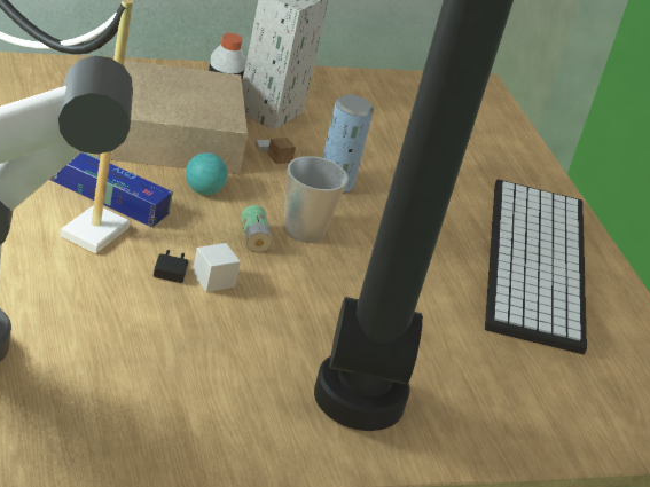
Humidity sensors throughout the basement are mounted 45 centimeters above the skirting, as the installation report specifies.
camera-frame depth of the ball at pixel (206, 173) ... 195 centimeters.
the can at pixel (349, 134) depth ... 200 centimeters.
